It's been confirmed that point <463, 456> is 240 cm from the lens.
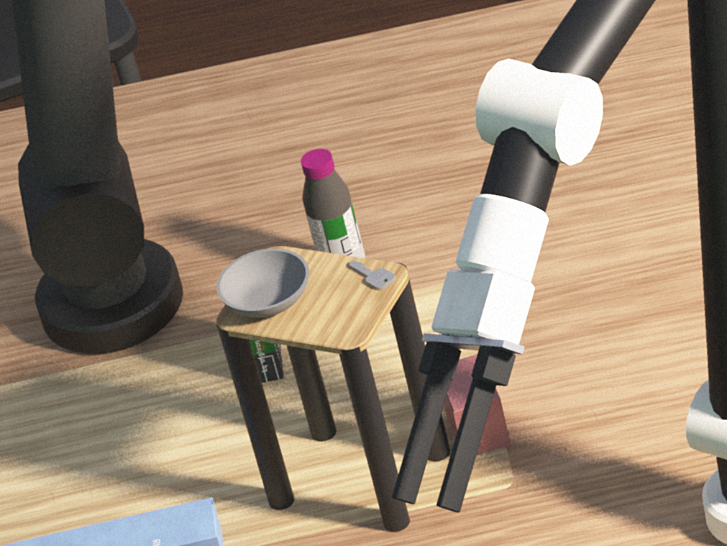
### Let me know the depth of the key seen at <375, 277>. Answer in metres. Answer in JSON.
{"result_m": 2.93}

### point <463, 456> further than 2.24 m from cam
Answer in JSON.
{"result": true}

